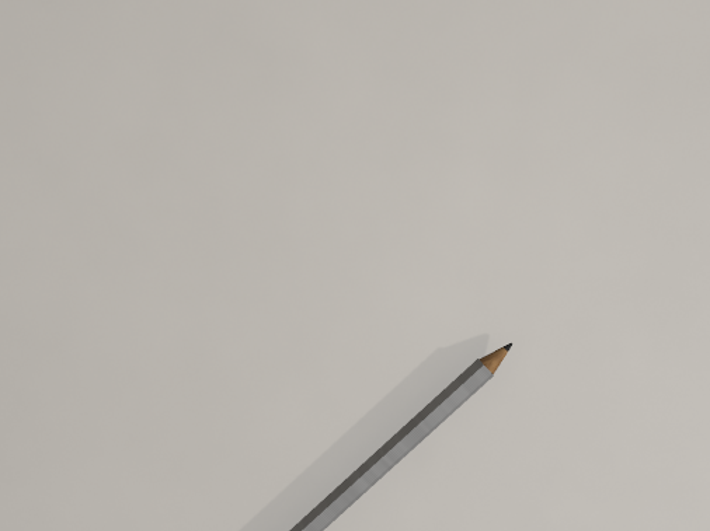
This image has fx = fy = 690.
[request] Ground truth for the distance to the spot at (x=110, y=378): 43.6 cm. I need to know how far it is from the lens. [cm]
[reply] The spot at (x=110, y=378) is at a depth of 43.6 cm.
